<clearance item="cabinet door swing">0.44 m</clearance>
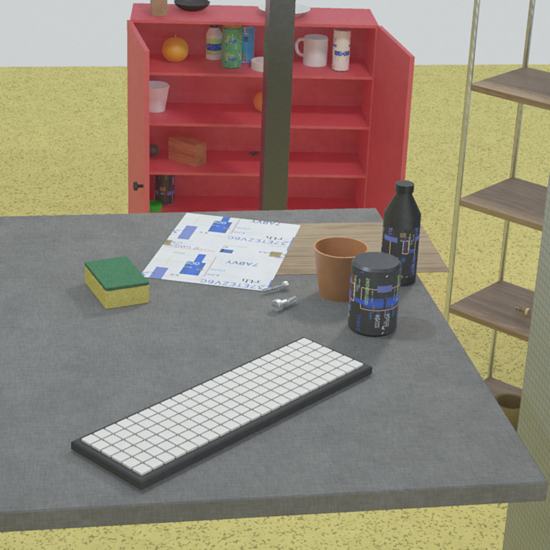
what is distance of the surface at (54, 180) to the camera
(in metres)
5.13 m
